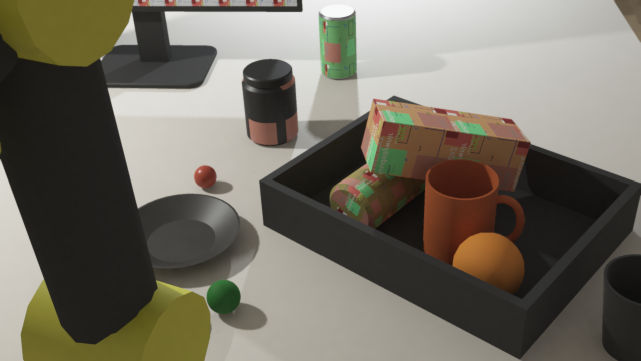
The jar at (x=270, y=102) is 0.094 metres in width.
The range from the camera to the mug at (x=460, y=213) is 1.103 metres.
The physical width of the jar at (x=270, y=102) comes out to 0.094 metres.
